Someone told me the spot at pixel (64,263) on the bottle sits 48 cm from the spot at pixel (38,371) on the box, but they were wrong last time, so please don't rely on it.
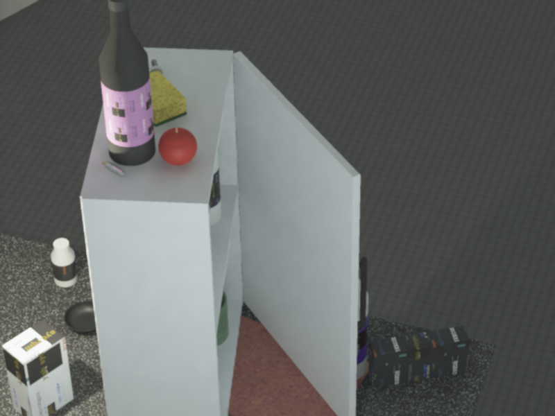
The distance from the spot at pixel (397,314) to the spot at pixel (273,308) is 139 cm.
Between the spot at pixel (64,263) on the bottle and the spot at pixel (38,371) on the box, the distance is 35 cm.
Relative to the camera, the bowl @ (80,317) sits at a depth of 334 cm.
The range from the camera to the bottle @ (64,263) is 337 cm.
